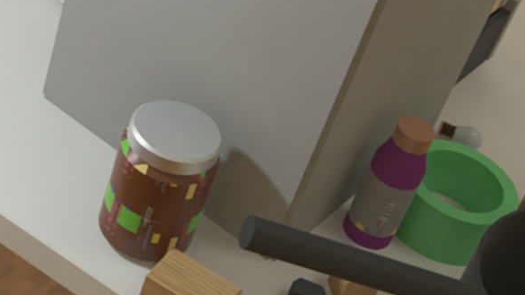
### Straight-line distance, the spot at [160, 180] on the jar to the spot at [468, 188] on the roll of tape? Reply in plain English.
Around 324 mm, point to point.

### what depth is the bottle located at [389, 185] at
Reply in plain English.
Its depth is about 926 mm.

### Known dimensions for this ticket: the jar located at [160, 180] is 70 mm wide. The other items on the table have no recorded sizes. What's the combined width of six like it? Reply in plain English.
Going by the figure you gave, it's 420 mm.

